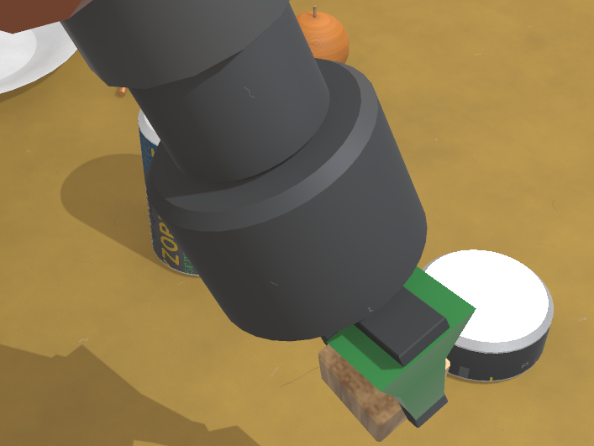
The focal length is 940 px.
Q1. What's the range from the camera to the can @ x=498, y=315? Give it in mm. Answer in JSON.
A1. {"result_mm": 558}

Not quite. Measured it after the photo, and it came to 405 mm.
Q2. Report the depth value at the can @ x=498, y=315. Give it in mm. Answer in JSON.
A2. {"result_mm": 405}

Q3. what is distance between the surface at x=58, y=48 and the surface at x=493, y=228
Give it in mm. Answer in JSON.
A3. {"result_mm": 291}

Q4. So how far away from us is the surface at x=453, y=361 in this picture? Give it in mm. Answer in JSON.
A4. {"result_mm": 403}

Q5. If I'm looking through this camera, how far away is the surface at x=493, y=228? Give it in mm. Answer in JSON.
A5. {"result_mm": 484}

